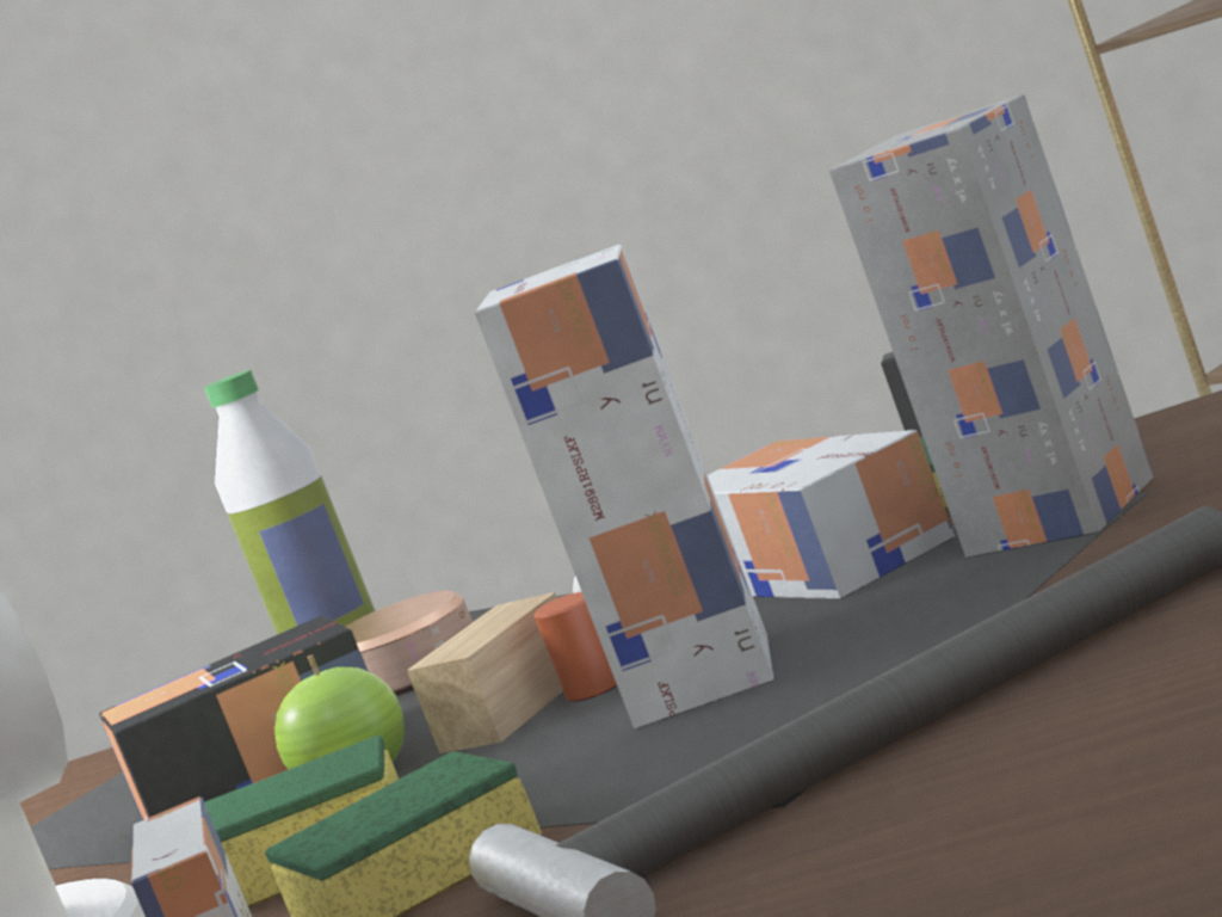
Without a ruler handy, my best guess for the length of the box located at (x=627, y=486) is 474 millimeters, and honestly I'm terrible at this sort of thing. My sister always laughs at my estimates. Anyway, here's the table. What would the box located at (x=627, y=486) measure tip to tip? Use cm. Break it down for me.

Depth ≈ 103.0 cm
Edges: (545, 271), (706, 703)
Span in the image = √((706 − 545)² + (703 − 271)²) = 461 px
Focal length ≈ 2300 px
True span = depth × span in the image / focal length = 103.0 × 461 / 2300 = 20.6 cm
